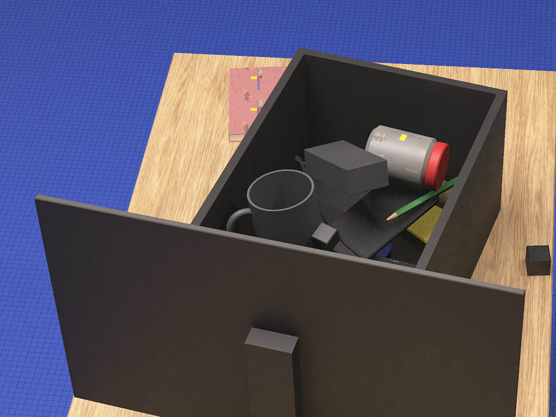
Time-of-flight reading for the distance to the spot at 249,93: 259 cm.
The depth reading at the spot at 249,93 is 259 cm.
